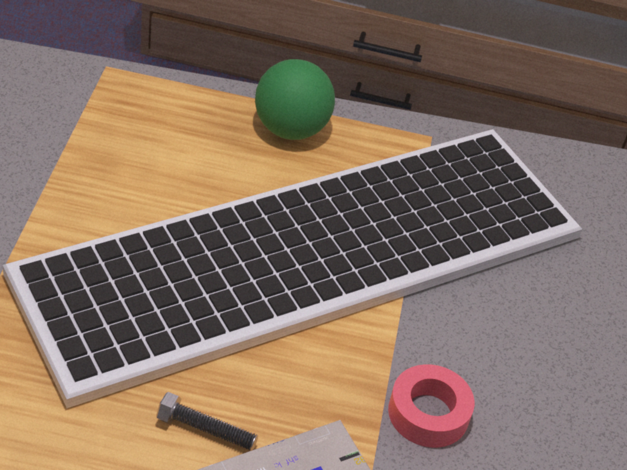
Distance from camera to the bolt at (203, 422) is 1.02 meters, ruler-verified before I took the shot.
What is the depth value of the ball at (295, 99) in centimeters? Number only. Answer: 124.4
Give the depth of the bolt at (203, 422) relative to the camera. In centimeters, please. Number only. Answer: 102
